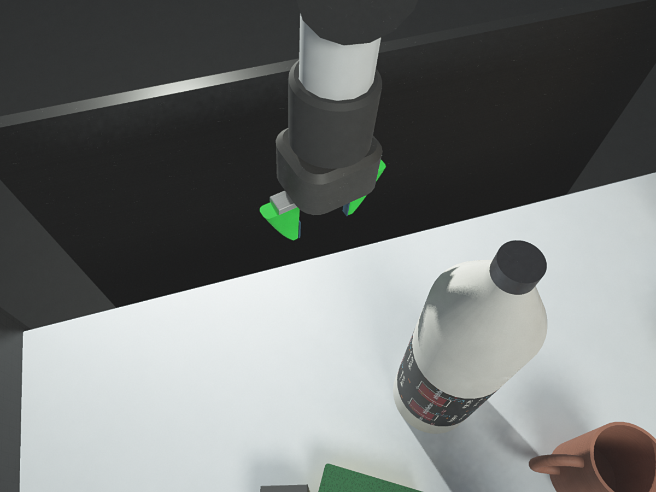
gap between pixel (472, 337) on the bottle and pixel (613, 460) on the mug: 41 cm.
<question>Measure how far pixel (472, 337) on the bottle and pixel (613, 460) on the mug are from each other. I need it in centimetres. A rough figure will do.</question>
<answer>41 cm</answer>
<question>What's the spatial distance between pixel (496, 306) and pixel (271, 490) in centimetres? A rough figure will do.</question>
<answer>39 cm</answer>
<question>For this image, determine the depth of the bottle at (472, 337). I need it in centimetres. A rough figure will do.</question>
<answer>45 cm</answer>
